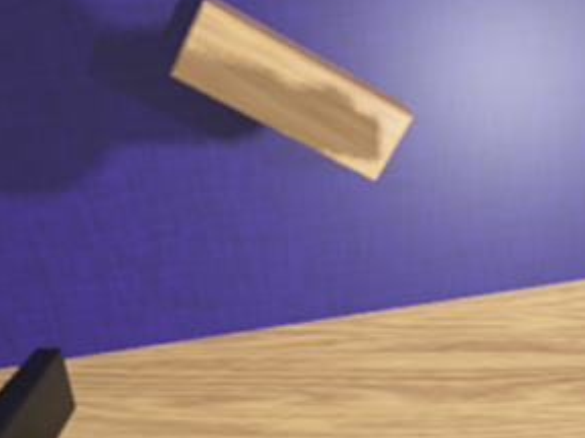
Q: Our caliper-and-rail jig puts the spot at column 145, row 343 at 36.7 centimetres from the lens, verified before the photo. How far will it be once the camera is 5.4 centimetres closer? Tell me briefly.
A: That comes to 31.3 centimetres.
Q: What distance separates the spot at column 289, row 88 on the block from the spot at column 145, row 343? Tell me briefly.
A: I get 18.7 centimetres.
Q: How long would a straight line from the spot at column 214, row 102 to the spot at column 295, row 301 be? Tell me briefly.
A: 12.5 centimetres
